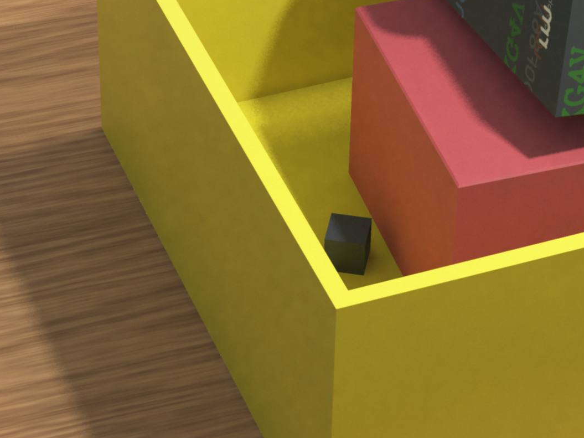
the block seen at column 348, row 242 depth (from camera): 40.8 inches
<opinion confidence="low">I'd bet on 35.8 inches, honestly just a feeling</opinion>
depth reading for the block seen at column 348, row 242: 40.8 inches
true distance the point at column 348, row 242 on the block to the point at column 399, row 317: 6.6 inches
